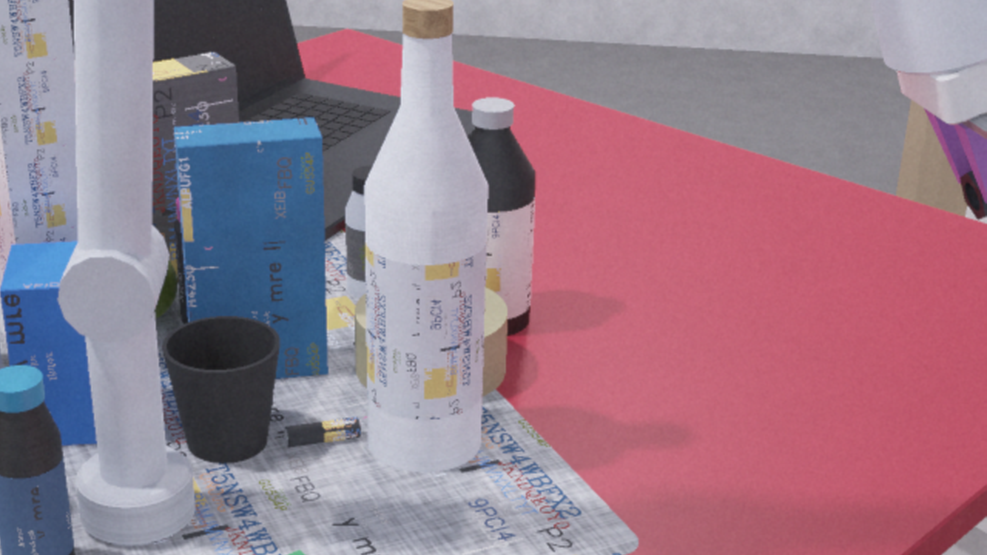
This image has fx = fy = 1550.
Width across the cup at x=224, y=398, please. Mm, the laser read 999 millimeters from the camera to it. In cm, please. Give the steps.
Distance ≈ 99.9 cm (given)
Opposite edges: (173, 390), (273, 390)
Size in pixels = 273 − 173 = 100 px
True size = distance × size in pixels / focal length = 99.9 × 100 / 1550 = 6.4 cm
